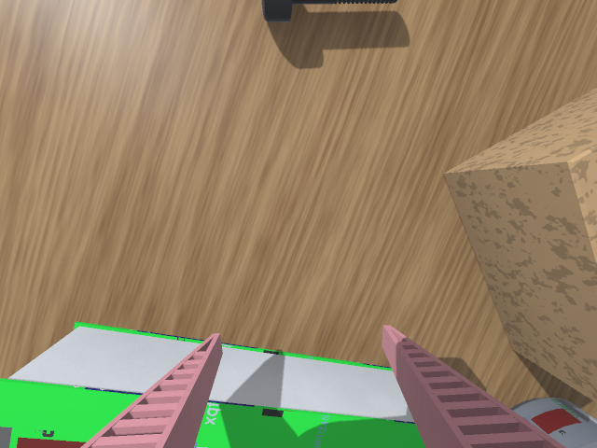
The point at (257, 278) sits 12.3 centimeters from the camera.
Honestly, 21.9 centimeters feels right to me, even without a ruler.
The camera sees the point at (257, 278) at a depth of 12.3 centimeters.
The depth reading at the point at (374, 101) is 11.8 centimeters.
